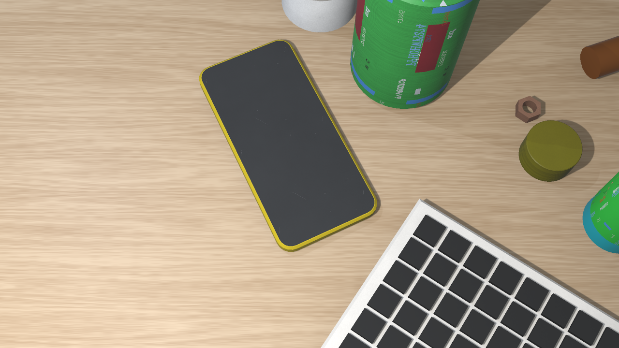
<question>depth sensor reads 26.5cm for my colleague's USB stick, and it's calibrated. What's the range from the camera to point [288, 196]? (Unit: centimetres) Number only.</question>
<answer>50.6</answer>
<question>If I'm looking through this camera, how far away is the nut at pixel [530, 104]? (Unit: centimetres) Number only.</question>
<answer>54.1</answer>
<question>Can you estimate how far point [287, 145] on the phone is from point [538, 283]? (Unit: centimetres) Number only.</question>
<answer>19.2</answer>
